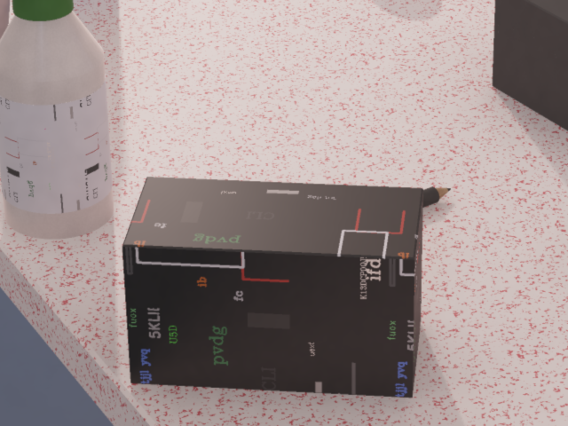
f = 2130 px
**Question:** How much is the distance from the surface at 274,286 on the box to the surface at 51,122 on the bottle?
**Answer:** 7 inches

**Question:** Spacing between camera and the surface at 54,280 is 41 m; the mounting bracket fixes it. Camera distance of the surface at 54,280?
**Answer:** I think there's been a mix-up: it looks like 41.3 inches, not 41 m.

